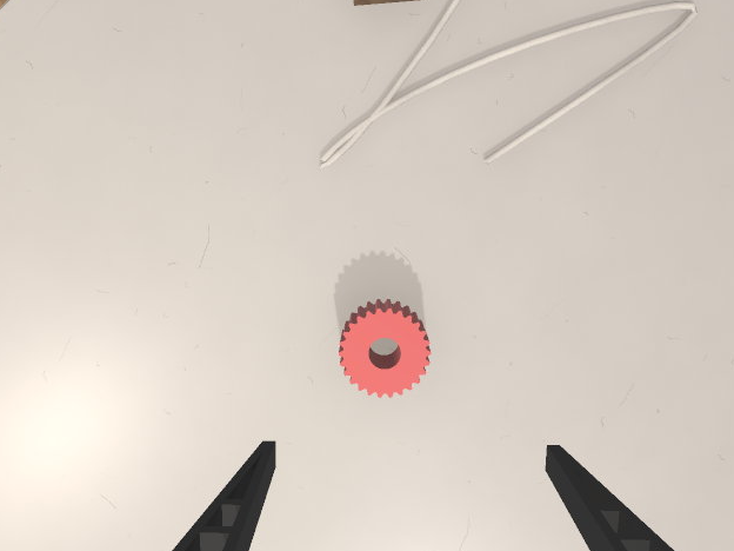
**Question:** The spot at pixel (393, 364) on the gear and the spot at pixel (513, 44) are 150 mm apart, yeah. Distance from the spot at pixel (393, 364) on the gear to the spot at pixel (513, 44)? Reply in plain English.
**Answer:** 150 mm, going by the figure you gave.

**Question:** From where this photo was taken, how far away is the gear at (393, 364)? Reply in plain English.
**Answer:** That's 271 mm.

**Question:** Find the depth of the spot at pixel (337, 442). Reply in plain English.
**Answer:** It's 296 mm away.

